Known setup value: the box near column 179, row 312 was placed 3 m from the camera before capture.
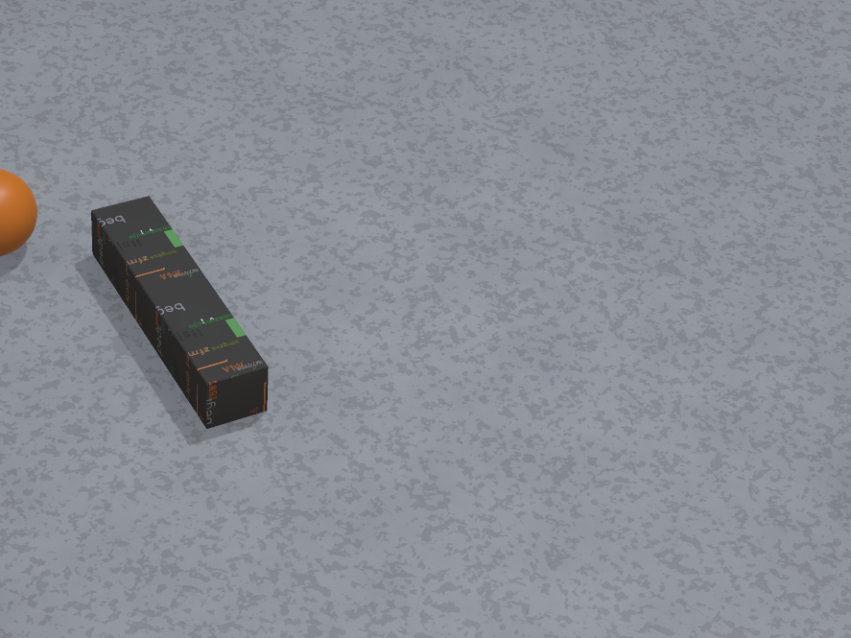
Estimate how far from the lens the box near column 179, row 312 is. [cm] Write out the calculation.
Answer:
Depth ≈ 300.0 cm, as given
No estimate is needed, so the answer is 300.0 cm.
